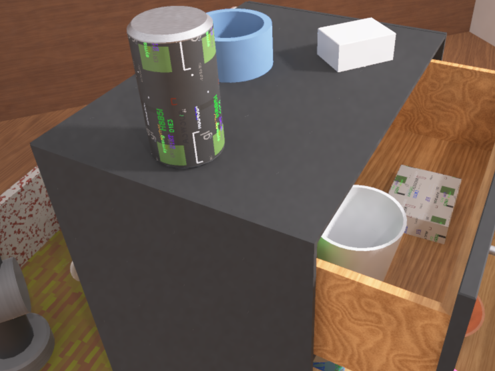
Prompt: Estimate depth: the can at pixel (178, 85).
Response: I'd say 402 mm.

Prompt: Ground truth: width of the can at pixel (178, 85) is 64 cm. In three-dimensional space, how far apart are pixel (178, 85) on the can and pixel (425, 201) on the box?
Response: Roughly 324 mm in a straight line.

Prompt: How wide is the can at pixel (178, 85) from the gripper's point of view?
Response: It looks closer to 64 mm, so I'd double-check that 64 cm.

